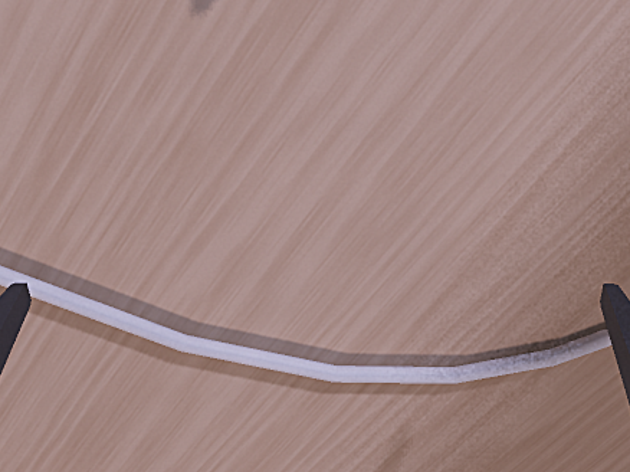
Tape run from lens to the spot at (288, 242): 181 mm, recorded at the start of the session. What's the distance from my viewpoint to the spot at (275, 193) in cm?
17.4
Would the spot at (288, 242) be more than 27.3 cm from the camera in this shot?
no
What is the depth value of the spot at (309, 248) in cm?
18.2
